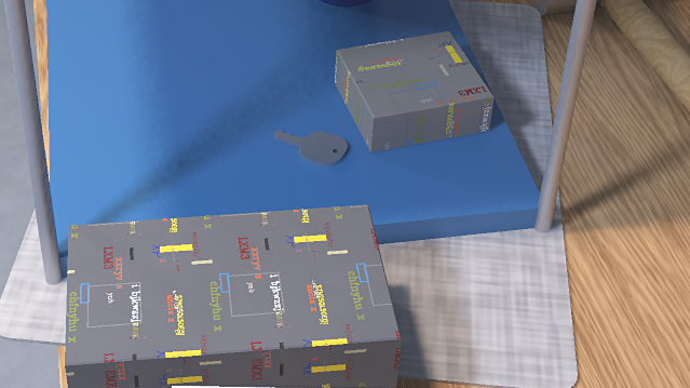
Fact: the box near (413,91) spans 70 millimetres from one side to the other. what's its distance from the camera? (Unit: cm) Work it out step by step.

Actual size ≈ 7.0 cm (given)
Opposite edges: (346, 102), (480, 77)
Size in pixels = √((480 - 346)² + (102 - 77)²) = 136 px
Focal length ≈ 1240 px
Distance = focal length · actual size / size in pixels = 1240 · 7.0 / 136 = 63.8 cm
